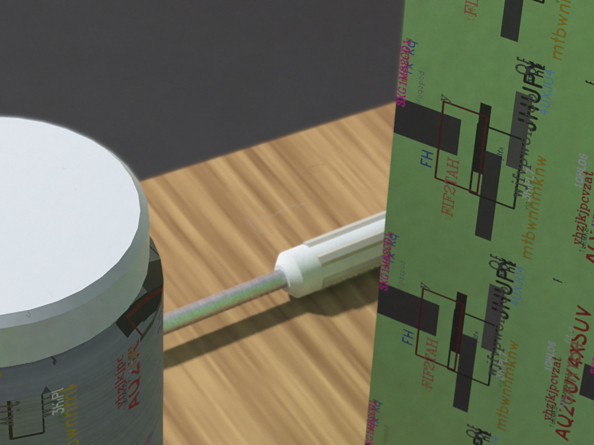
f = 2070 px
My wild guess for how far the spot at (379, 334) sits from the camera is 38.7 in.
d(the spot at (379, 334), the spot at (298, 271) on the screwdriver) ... 4.1 in.
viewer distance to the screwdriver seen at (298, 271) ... 24.5 in.
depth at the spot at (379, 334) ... 20.5 in.
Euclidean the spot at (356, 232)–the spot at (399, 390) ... 4.4 in.
